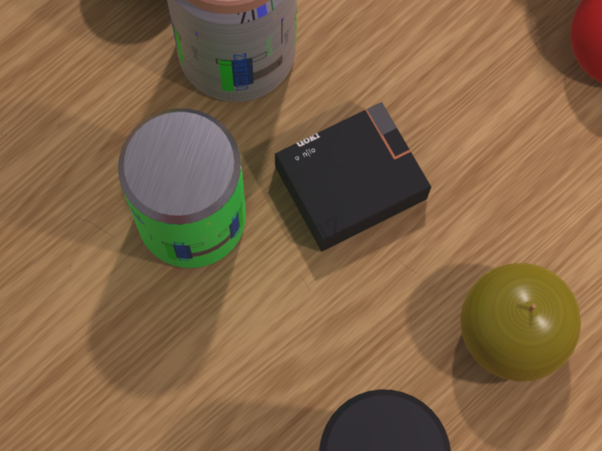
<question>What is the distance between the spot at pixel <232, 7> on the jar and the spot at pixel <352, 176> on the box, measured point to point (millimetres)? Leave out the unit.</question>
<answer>152</answer>
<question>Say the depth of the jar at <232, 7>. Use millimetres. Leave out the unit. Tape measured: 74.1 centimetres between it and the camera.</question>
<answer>741</answer>
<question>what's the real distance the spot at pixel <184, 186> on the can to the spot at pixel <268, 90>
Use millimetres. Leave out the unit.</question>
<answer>156</answer>
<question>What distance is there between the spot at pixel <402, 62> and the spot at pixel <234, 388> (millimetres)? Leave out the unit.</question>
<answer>267</answer>
